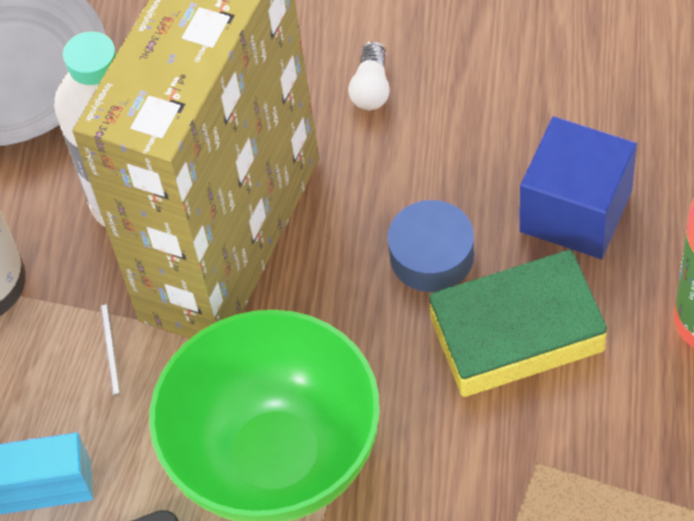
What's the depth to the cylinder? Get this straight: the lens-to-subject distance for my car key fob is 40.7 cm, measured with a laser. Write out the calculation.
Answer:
True size ≈ 5.4 cm
Edge pixels: (389, 246), (473, 246)
Size in pixels = 473 − 389 = 84 px
Focal length ≈ 1890 px
Depth = focal length × true size / size in pixels = 1890 × 5.4 / 84 = 121.5 cm
